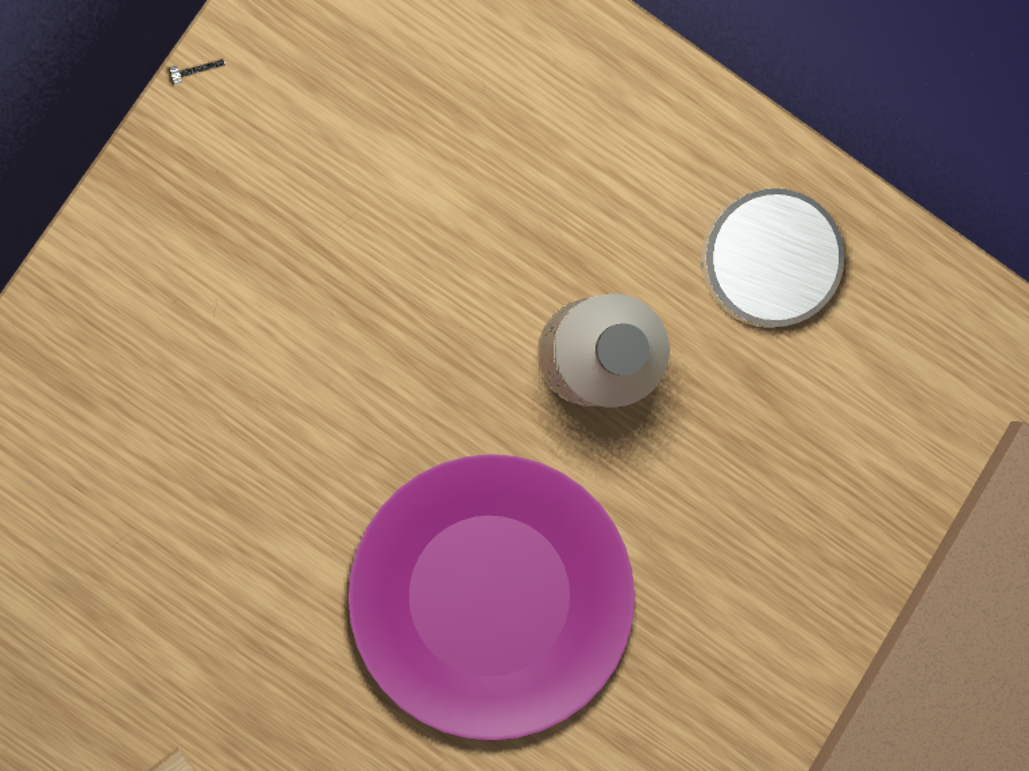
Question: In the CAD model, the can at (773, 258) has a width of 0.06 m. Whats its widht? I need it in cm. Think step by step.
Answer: Actual size = 6.0 cm, as given
No estimate is needed, so the answer is 6.0 cm.
